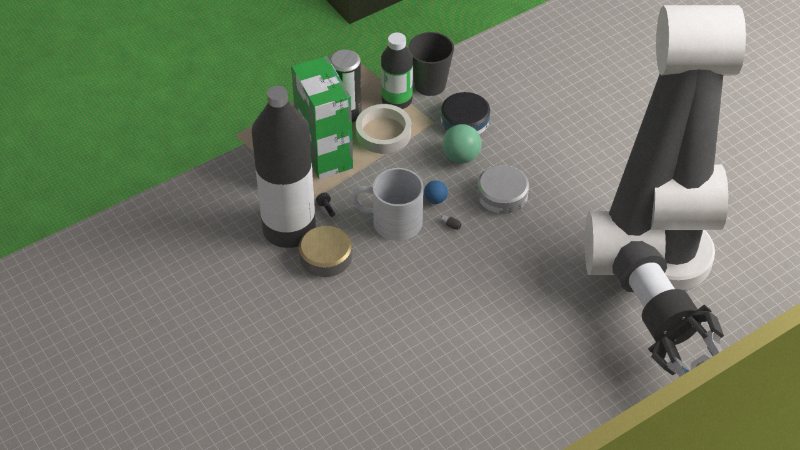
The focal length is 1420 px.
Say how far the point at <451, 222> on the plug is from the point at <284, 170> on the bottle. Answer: 0.32 meters
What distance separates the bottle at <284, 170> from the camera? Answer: 2.17 meters
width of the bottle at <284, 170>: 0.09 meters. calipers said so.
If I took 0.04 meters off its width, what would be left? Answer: 0.05 meters
